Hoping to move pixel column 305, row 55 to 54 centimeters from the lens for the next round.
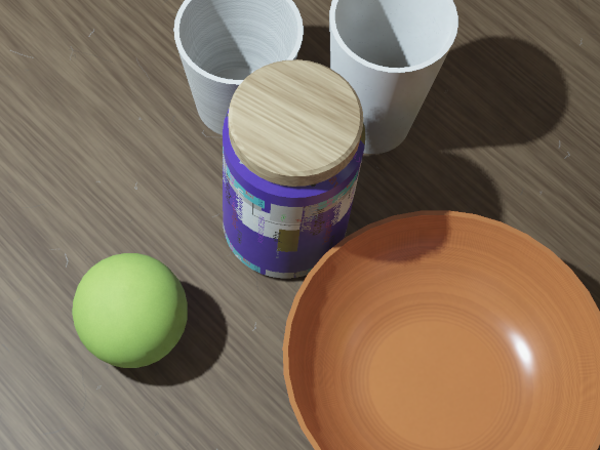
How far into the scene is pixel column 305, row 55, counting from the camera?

About 80.4 centimeters.

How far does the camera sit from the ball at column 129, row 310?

I'd estimate 64.9 centimeters.

